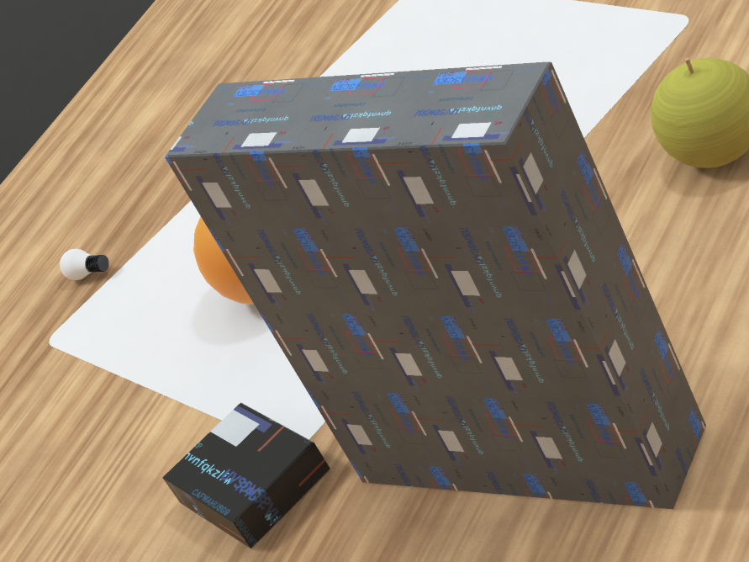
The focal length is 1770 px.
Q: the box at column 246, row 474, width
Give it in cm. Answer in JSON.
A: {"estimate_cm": 6.8}
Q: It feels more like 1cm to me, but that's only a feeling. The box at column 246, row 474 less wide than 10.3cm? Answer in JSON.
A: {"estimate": true}
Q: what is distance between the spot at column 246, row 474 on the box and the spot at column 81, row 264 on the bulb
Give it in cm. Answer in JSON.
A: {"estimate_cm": 30.6}
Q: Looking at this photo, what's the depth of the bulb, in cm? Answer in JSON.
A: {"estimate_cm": 122.6}
